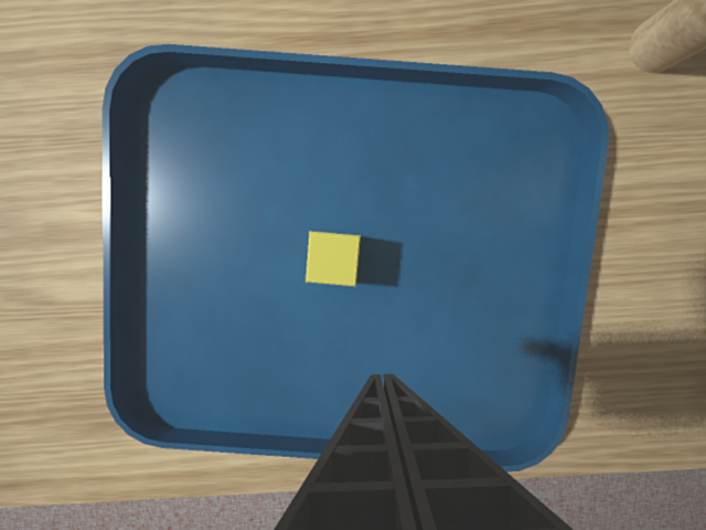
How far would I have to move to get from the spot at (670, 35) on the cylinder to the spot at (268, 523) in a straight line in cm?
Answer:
140.8
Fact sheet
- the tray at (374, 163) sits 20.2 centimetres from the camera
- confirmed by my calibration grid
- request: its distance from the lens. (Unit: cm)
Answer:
20.2
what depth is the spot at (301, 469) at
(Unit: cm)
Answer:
22.6
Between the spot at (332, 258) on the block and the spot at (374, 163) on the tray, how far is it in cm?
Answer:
7
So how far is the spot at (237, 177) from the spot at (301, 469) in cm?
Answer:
20.7
